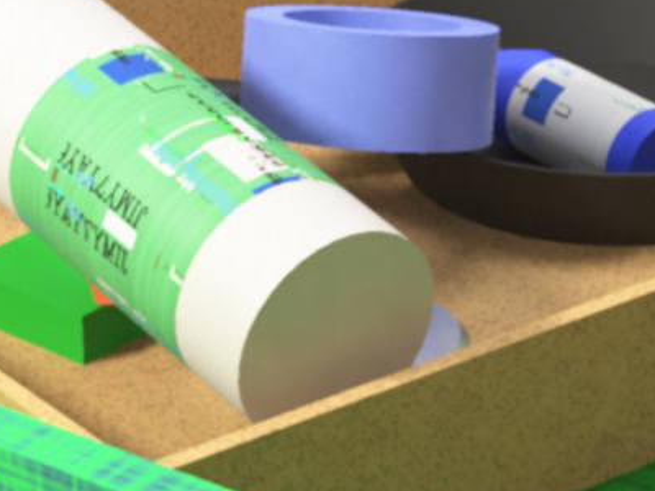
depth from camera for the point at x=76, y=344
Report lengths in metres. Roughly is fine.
Around 1.5 metres.
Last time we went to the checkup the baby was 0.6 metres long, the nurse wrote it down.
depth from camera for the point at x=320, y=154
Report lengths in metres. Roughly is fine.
It's roughly 1.7 metres from the lens.
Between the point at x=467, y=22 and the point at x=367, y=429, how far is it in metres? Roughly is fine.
About 0.3 metres apart.
